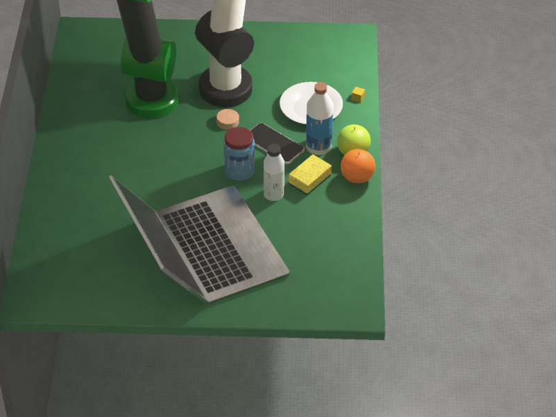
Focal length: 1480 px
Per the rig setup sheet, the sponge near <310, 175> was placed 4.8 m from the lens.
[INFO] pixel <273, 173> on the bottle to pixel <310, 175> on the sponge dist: 0.16 m
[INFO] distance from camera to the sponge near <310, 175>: 4.8 m
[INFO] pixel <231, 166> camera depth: 4.8 m
